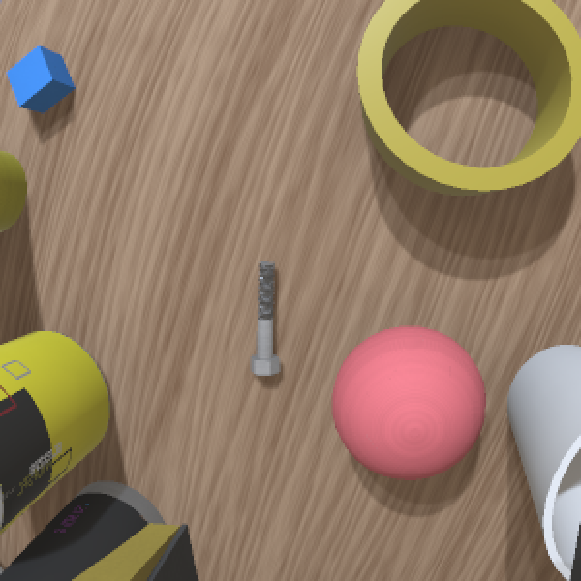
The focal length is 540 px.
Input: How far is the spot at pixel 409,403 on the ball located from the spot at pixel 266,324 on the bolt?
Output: 86 millimeters
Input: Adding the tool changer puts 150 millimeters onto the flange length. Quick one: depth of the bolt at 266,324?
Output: 253 millimeters
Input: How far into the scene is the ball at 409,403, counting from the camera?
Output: 192 millimeters
